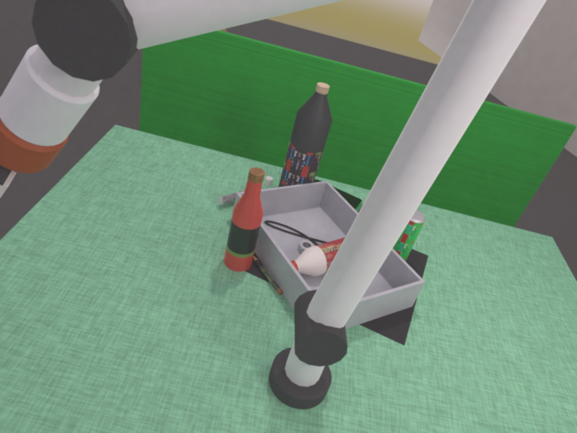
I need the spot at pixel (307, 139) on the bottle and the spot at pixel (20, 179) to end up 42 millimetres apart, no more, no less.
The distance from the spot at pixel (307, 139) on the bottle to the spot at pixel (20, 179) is 1602 millimetres.
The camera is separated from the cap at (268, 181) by 1294 millimetres.
